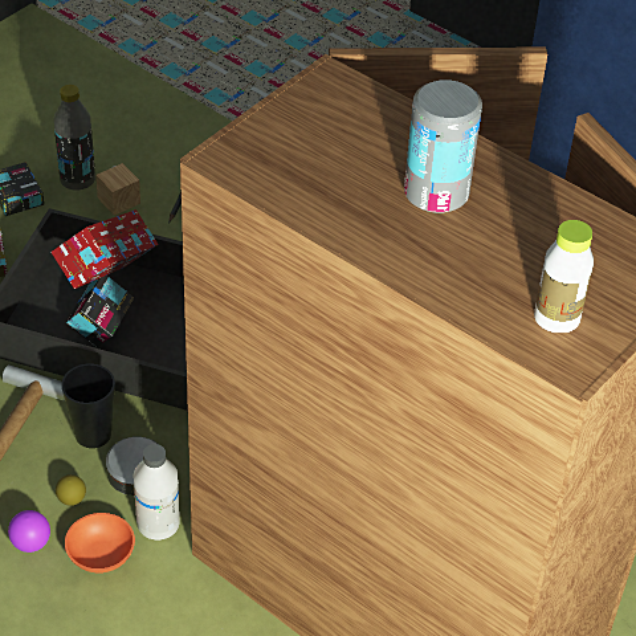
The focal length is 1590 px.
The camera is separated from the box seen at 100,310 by 2.4m.
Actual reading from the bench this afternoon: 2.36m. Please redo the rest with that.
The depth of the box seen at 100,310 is 2.36m.
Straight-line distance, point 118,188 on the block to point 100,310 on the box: 0.28m.
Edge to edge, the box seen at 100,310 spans 0.07m.
